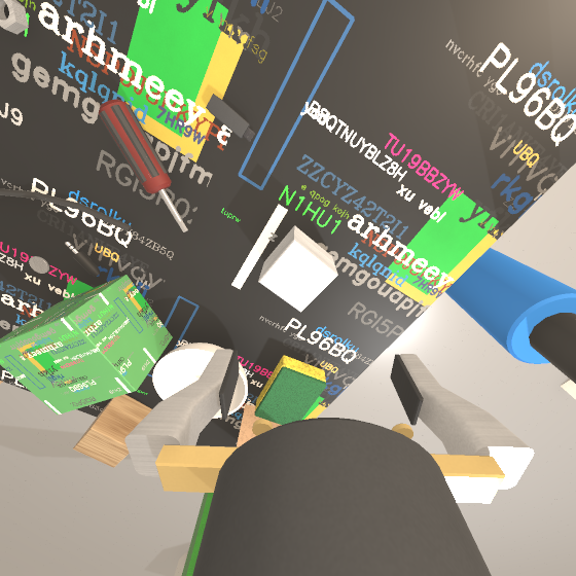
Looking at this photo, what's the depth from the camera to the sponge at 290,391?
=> 32.1 cm
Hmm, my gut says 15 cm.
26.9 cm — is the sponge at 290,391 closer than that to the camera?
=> No
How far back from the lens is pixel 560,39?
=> 19.1 cm
